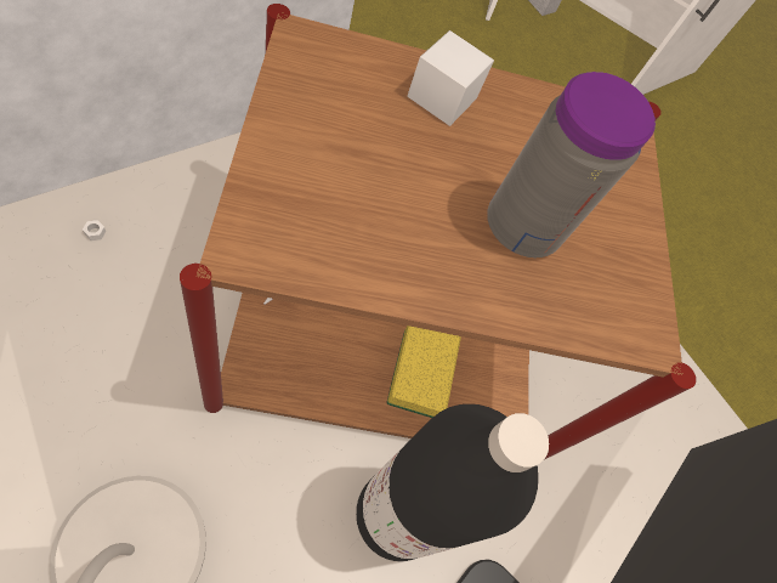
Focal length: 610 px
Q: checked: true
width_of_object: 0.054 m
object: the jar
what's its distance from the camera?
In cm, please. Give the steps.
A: Physical size ~ 5.4 cm, as given
Opposite edges: (532, 135), (604, 195)
Apparent size = sqrt((604 - 532)**2 + (195 - 135)**2) = 94 px
Distance from the camera = focal length * physical size / apparent size = 610 * 5.4 / 94 = 35.0 cm
